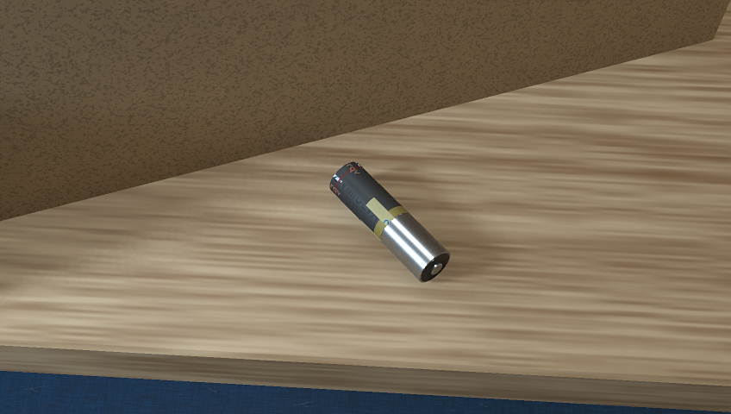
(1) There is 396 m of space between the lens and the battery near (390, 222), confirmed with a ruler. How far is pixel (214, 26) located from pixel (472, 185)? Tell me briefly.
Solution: Around 146 millimetres, point to point.
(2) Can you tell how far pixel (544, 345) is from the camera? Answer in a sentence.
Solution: The depth is 380 millimetres.
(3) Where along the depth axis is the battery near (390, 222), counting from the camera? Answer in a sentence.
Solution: Roughly 396 millimetres. The 396 m figure must have the wrong number or unit.
